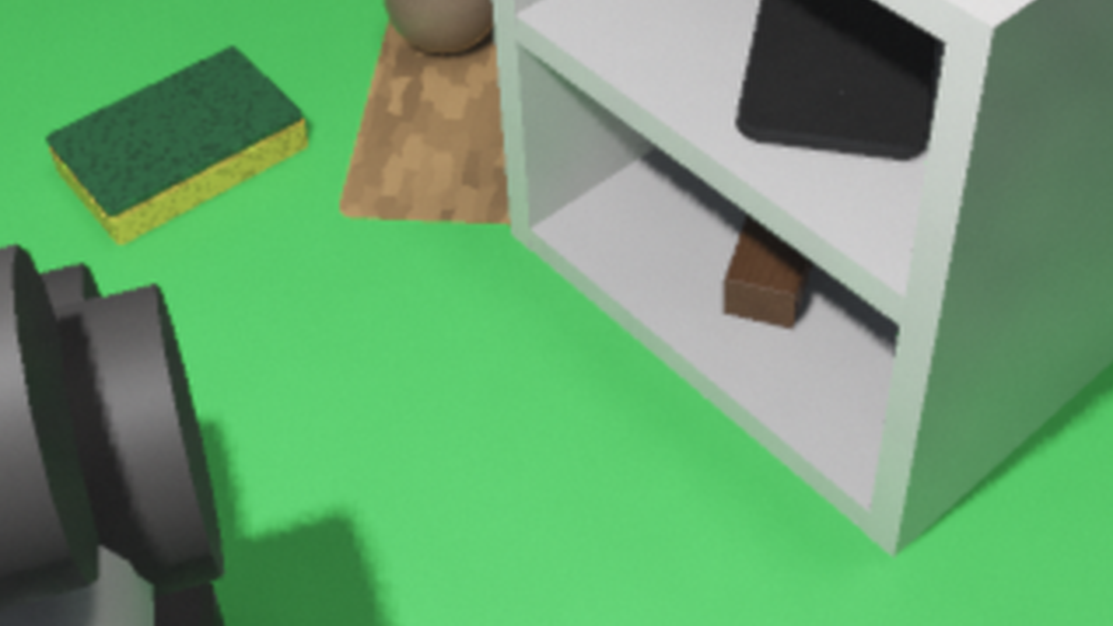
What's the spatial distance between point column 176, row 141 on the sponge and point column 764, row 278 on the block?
Going straight from point column 176, row 141 on the sponge to point column 764, row 278 on the block covers 31.4 cm.
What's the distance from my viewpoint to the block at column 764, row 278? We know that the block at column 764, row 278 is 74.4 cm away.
The block at column 764, row 278 sits 74.4 cm from the camera.
